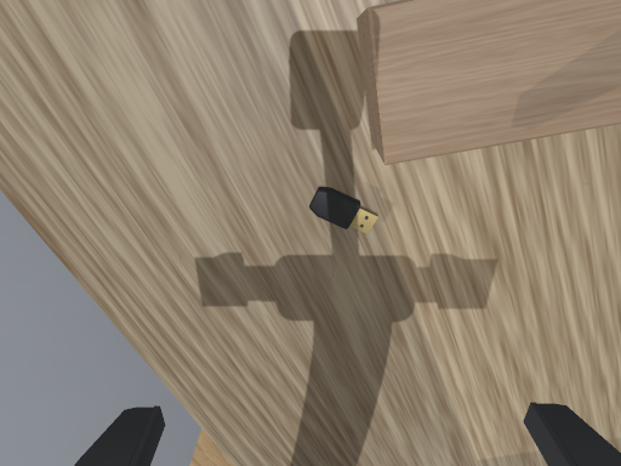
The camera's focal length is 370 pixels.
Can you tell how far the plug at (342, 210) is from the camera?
197 mm.
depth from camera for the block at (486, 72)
129 mm.
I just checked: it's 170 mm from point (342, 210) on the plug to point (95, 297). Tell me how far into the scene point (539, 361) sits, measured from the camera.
251 mm.
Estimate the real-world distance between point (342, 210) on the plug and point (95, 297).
170 mm.
